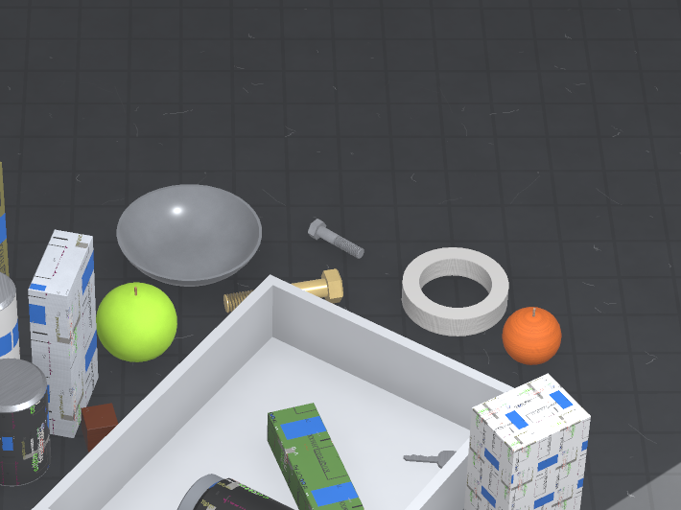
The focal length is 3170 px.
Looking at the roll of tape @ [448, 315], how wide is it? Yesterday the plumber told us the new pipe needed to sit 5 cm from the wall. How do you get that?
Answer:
Distance ≈ 328.2 cm
Edges: (402, 291), (507, 291)
Apparent span = 507 - 402 = 105 px
True span = distance · apparent span / focal length = 328.2 · 105 / 3170 = 10.9 cm
